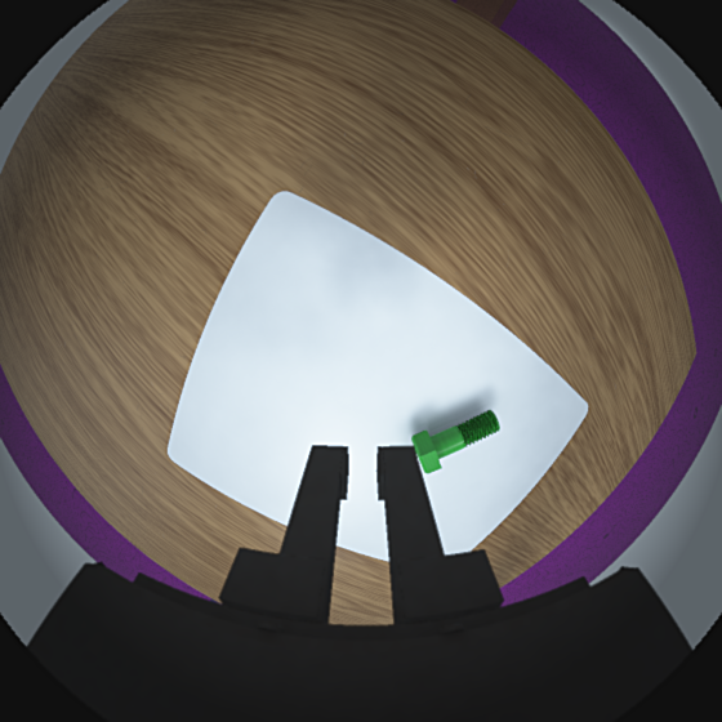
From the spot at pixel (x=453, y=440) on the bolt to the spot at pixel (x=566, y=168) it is 26.8 cm.
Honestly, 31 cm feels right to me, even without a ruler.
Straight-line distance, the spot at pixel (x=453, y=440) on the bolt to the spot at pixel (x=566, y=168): 26.8 cm.
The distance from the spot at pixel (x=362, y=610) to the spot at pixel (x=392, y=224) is 47.7 cm.
